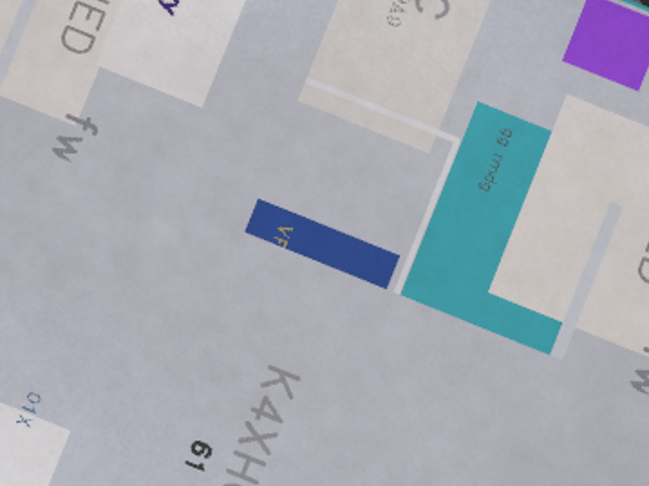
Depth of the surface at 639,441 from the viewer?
Around 20.7 cm
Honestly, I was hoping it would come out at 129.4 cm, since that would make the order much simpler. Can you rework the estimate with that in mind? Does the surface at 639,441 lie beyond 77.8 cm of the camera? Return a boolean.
False
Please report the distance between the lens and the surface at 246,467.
Around 20.5 cm
